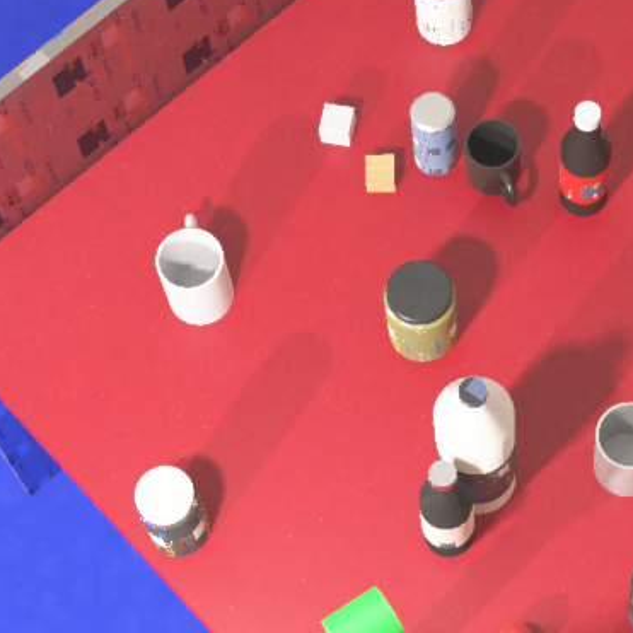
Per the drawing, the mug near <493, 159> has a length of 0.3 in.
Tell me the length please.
That 0.3 in doesn't fit this picture. I'd estimate 0.3 feet.
